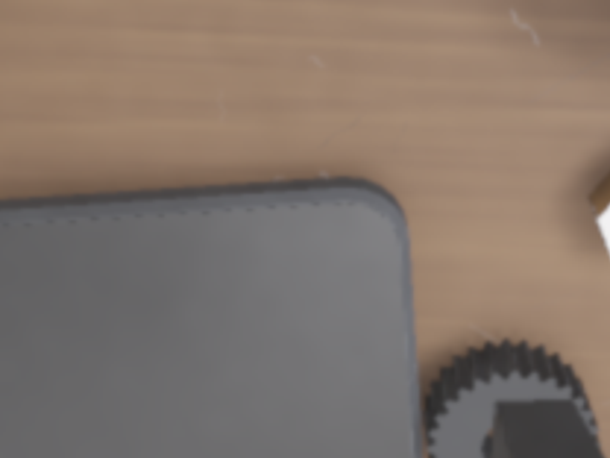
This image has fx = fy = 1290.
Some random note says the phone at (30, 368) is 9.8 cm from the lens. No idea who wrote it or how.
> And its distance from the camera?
22.1 cm
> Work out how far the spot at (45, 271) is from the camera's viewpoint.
21.3 cm
